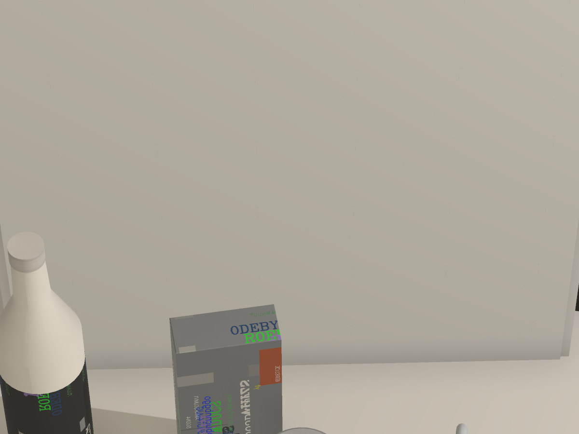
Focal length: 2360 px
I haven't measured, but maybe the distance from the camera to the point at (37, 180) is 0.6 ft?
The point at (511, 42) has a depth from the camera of 6.3 ft.
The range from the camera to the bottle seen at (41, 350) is 6.5 ft.
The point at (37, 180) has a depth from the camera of 6.6 ft.
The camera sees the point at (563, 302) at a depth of 7.1 ft.
